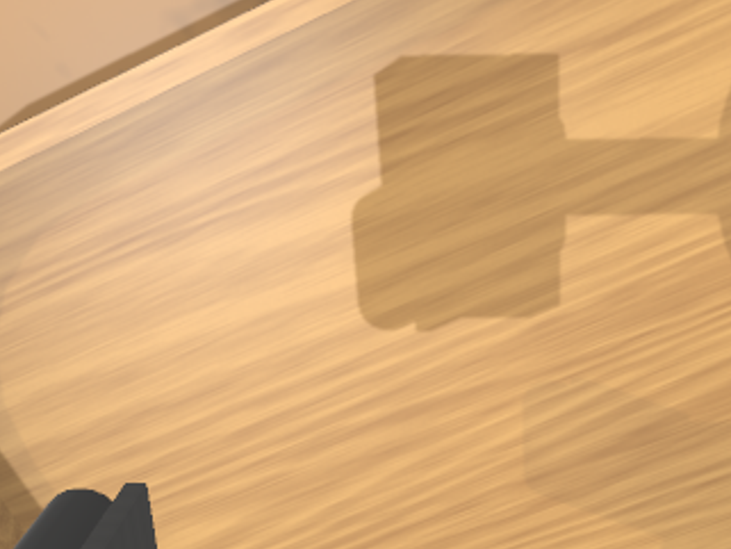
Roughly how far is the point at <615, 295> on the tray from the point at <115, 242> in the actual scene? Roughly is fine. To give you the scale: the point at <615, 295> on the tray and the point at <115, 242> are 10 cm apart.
10 cm
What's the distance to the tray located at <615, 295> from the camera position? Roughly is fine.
About 21 cm
